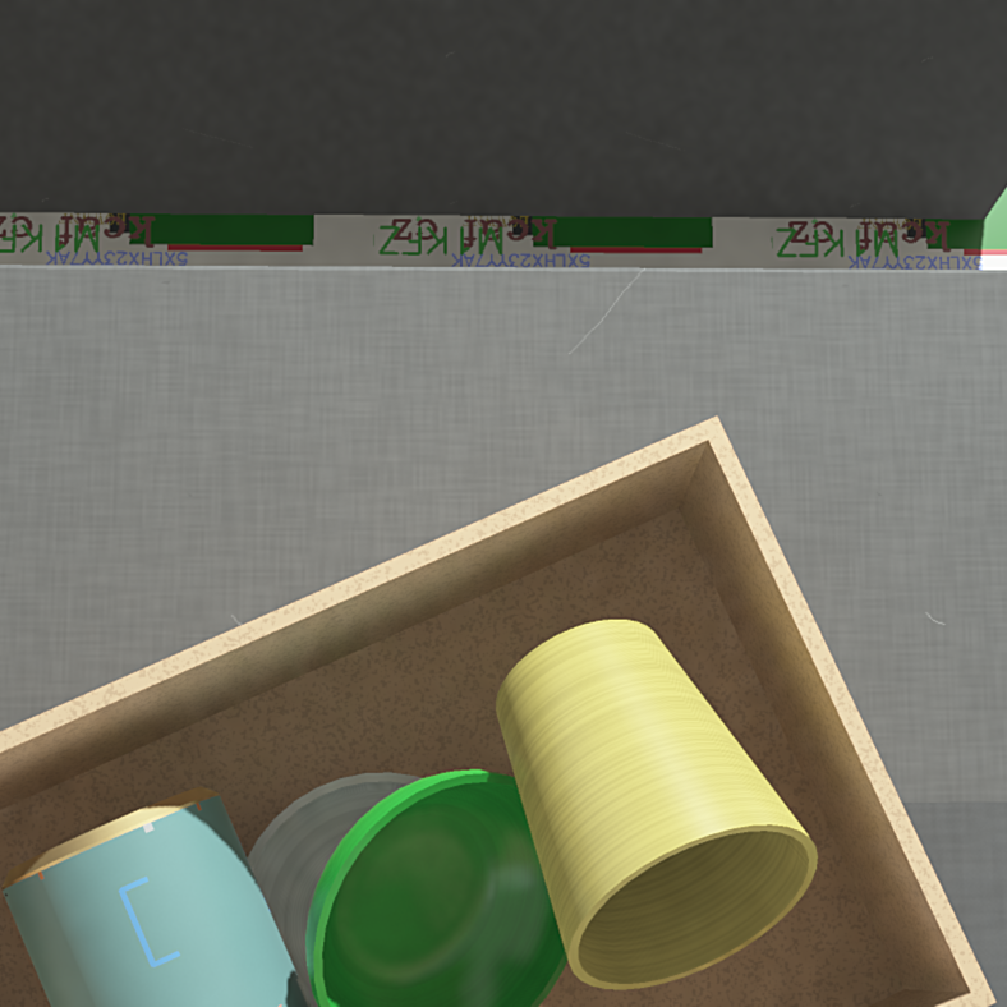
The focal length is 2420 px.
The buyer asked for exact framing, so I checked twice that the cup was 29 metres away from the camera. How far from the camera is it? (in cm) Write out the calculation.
29 metres can't be right, so I'll go by the picture.
Physical span: about 11.4 cm
Edges: (513, 668), (729, 955)
Apparent span = sqrt((729 - 513)^2 + (955 - 668)^2) = 359 px
Distance = focal length * physical span / apparent span = 2420 * 11.4 / 359 = 76.8 cm
